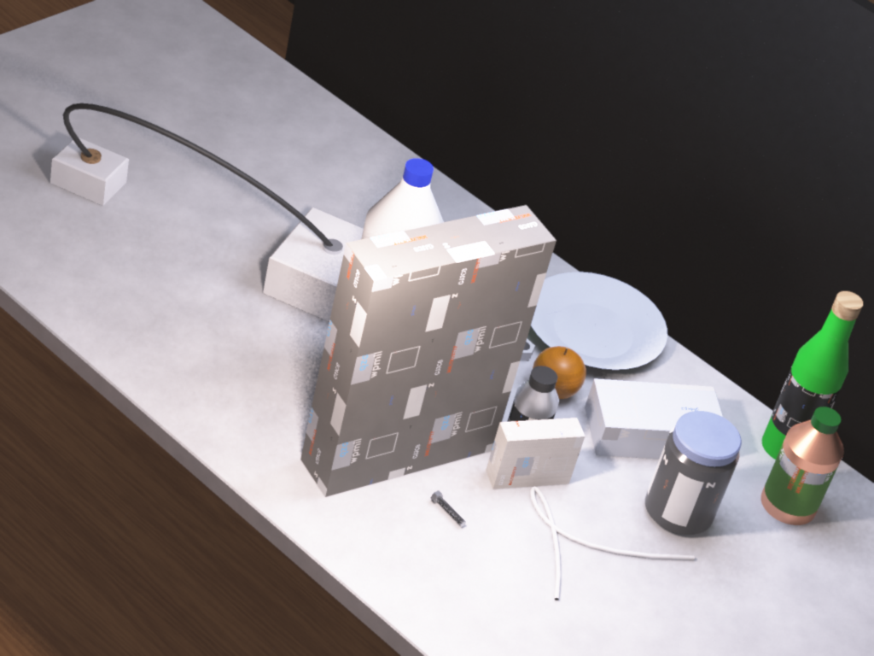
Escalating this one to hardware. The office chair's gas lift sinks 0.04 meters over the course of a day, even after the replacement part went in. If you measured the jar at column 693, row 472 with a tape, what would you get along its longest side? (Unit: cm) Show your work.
Depth ≈ 216.0 cm
Endpoints: (670, 531), (716, 414)
Size in the image = √((716 − 670)² + (531 − 414)²) = 126 px
Focal length ≈ 1970 px
Physical size = depth × size in the image ÷ focal length = 216.0 × 126 ÷ 1970 = 13.8 cm
